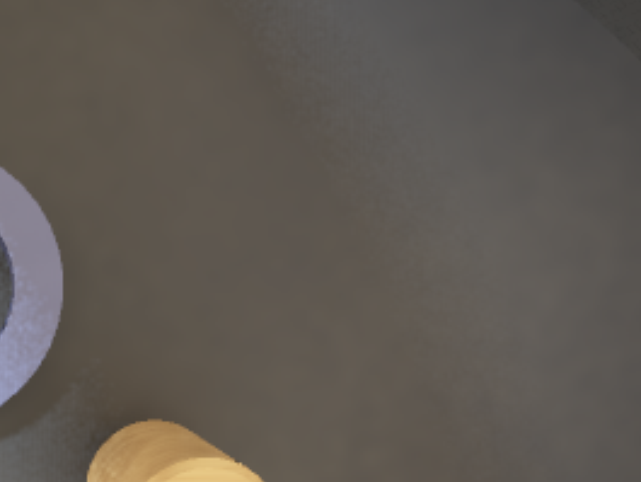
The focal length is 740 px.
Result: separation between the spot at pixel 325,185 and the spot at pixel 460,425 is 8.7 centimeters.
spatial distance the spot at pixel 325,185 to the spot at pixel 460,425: 8.7 centimeters.
